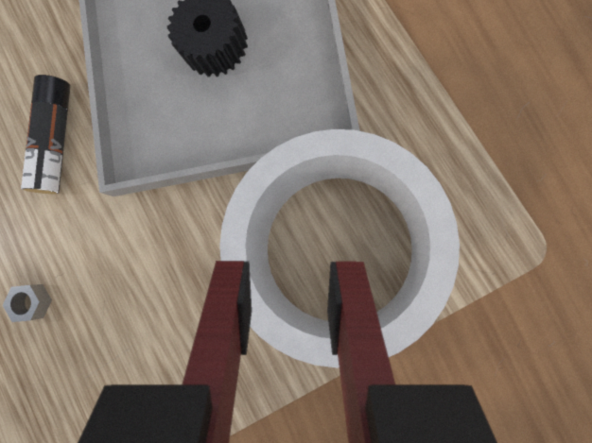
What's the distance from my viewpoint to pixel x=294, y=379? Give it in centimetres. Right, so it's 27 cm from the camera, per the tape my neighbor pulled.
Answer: 27 cm.
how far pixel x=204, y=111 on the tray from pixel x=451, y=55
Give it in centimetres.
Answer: I get 18 cm.
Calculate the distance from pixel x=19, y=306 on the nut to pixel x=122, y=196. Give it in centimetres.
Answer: Straight line: 11 cm.
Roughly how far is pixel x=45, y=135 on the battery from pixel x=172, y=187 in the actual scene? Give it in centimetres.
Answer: Straight line: 9 cm.
